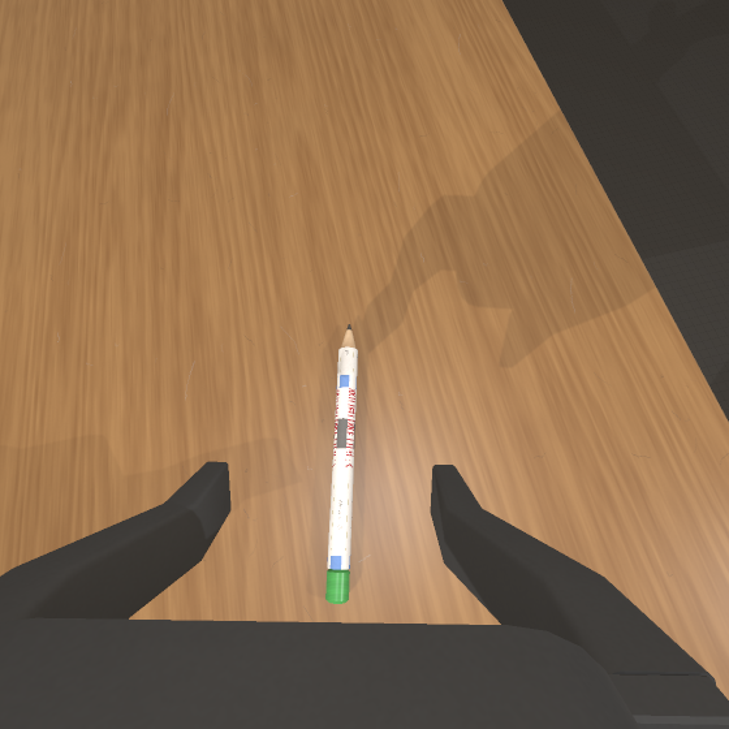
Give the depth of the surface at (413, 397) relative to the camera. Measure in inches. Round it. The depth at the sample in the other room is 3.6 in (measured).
7 in
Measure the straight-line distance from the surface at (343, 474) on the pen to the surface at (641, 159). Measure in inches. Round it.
65 in
